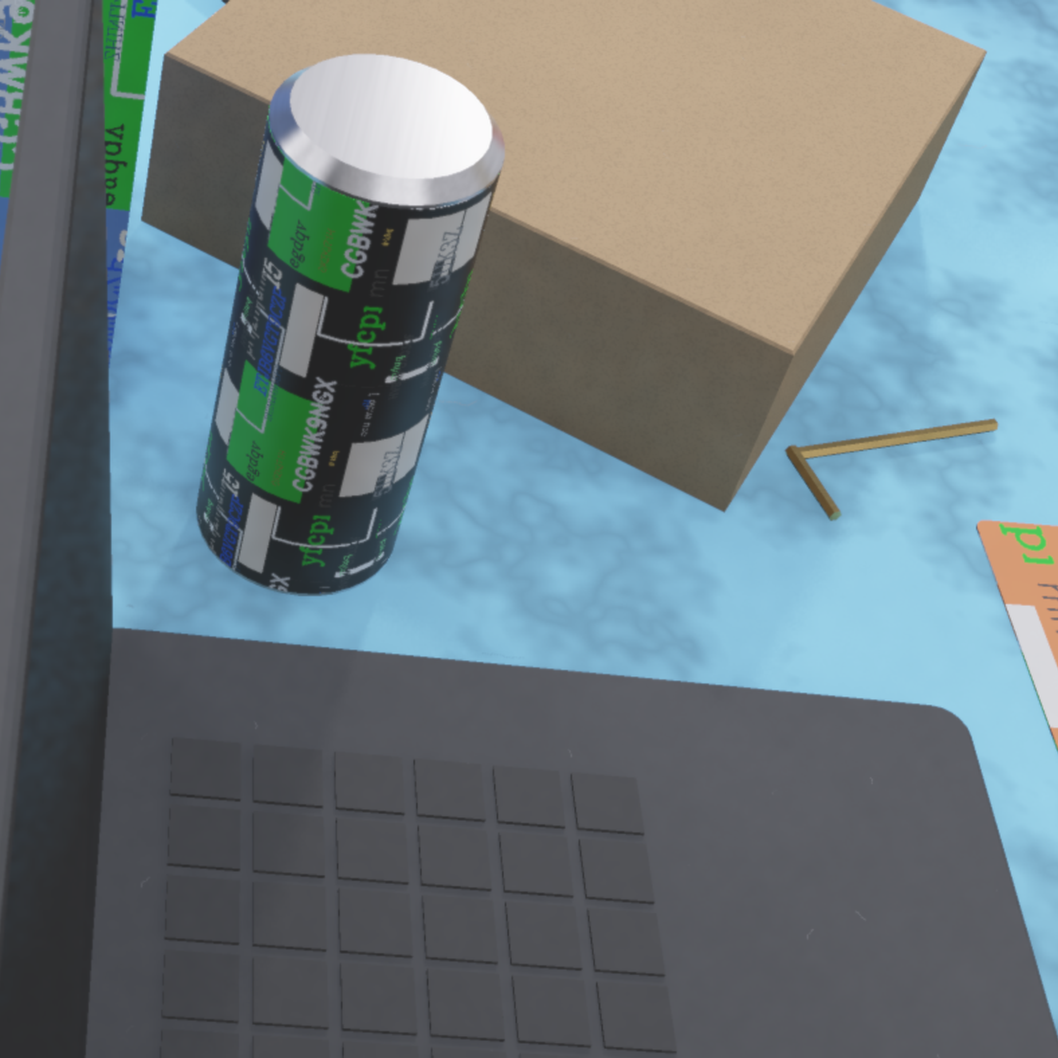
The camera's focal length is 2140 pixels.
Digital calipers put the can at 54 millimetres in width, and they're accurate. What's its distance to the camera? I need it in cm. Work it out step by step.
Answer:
Real size = 5.4 cm (your figure)
Opposite edges: (233, 298), (448, 352)
Size in the image = sqrt((448 - 233)^2 + (352 - 298)^2) = 222 px
Depth = focal length * real size / size in the image = 2140 * 5.4 / 222 = 52.1 cm
